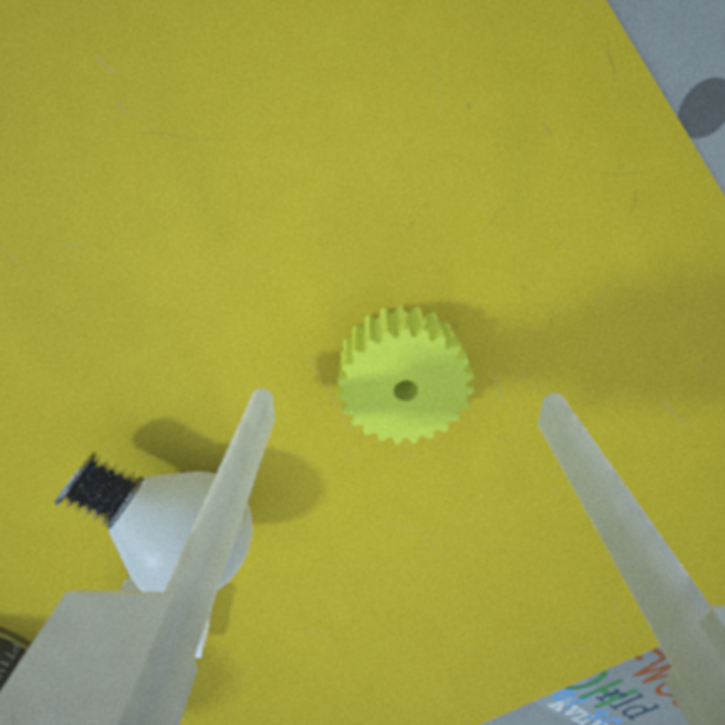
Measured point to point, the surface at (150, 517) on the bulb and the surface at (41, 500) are 0.07 m apart.
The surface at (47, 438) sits 0.14 m from the camera.
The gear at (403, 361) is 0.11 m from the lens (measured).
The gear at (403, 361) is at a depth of 0.11 m.
